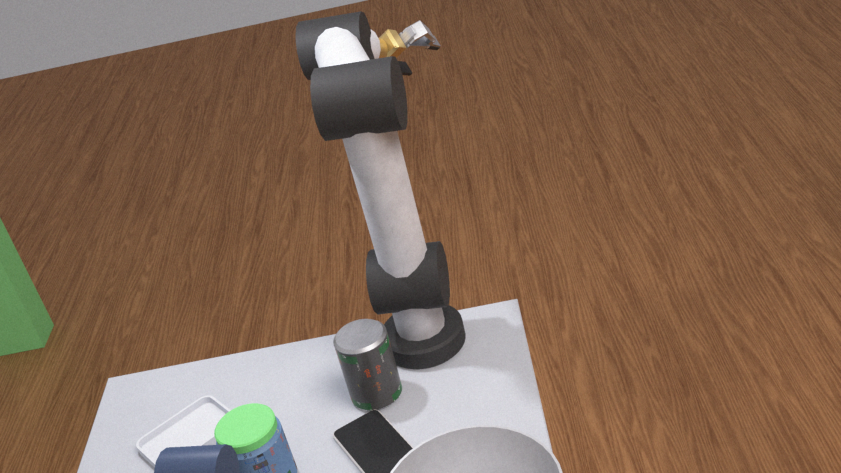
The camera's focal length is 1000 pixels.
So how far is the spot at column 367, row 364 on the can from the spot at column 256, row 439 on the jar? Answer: ~0.19 m
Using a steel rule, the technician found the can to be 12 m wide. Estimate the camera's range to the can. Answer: ~1.34 m
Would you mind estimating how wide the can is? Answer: I think there's been a mix-up: it looks like 0.07 m, not 12 m.
